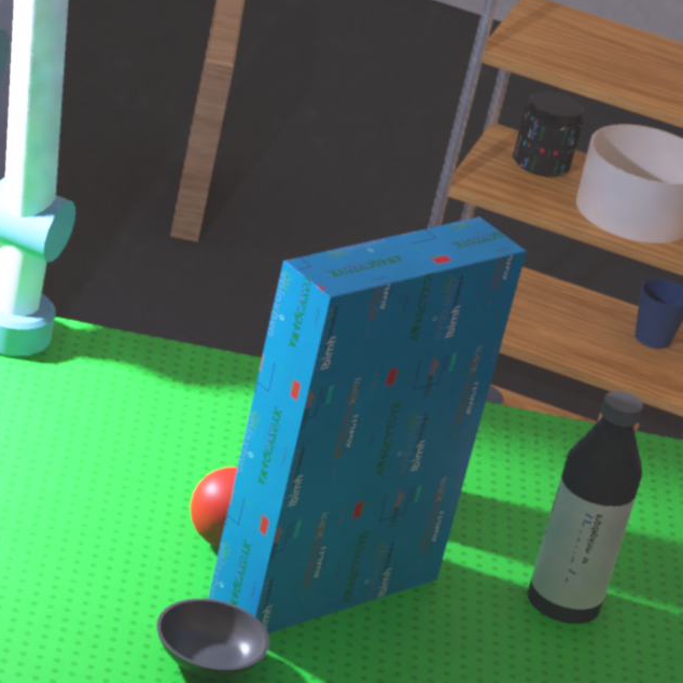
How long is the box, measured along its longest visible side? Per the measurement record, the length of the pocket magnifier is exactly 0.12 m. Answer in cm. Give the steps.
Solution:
Distance ≈ 222.2 cm
Opposite edges: (305, 620), (411, 232)
Span in pixels = sqrt((411 - 305)^2 + (620 - 232)^2) = 402 px
Focal length ≈ 2910 px
Real span = distance * span in pixels / focal length = 222.2 * 402 / 2910 = 30.7 cm
